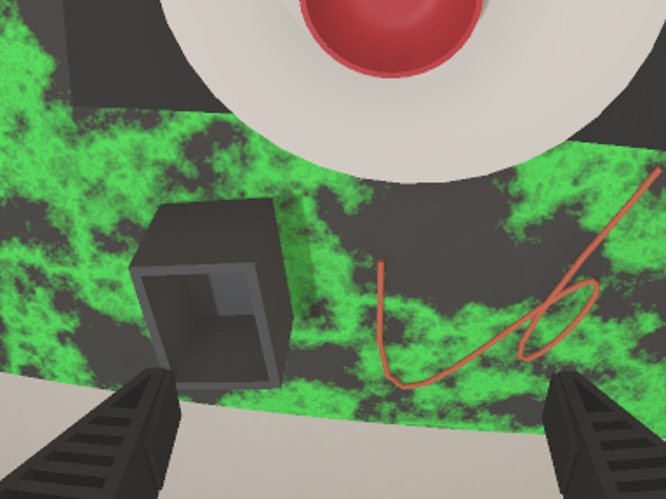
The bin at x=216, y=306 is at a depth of 481mm.
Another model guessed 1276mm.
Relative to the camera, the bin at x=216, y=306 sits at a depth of 481mm.
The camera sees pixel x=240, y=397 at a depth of 532mm.
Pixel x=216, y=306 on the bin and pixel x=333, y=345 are 83mm apart.
